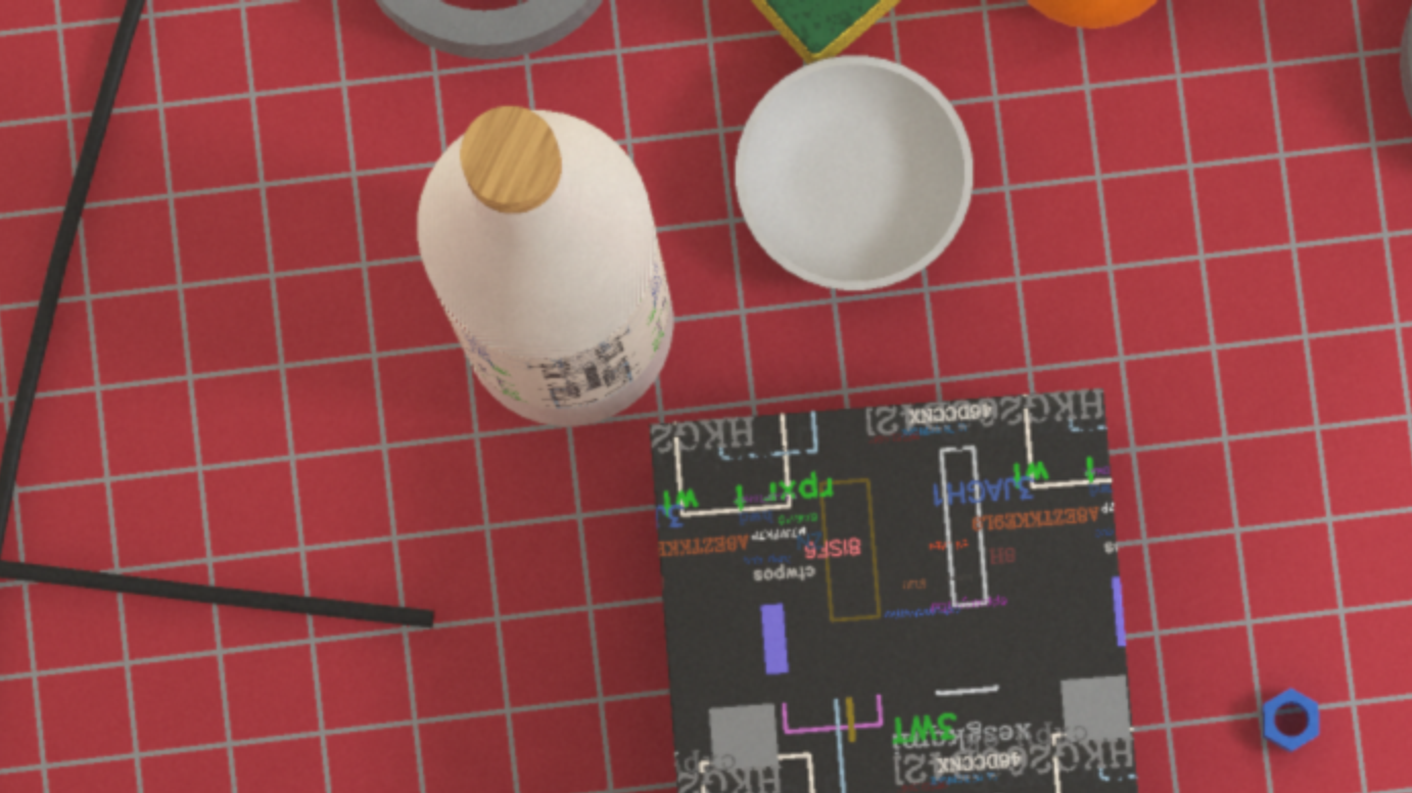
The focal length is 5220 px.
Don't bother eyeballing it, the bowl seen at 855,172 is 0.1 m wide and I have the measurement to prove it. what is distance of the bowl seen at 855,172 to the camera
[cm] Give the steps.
Real size = 10.0 cm (from the question)
Opposite edges: (736, 172), (971, 172)
Size in pixels = 971 - 736 = 235 px
Distance = focal length * real size / size in pixels = 5220 * 10.0 / 235 = 222.1 cm
